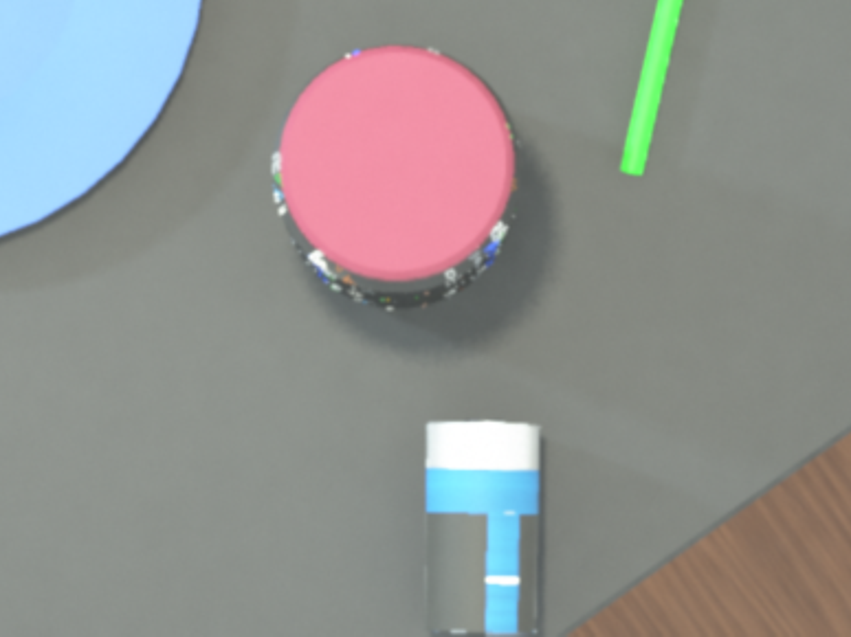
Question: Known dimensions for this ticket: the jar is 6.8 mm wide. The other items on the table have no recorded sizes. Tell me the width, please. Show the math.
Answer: 6.8 mm can't be right, so I'll go by the picture.
Distance from the camera: about 105.9 cm
Edge pixels: (273, 175), (520, 175)
Span in pixels = 520 - 273 = 247 px
Focal length: about 3830 px
Real span = distance from the camera * span in pixels / focal length = 105.9 * 247 / 3830 = 6.8 cm
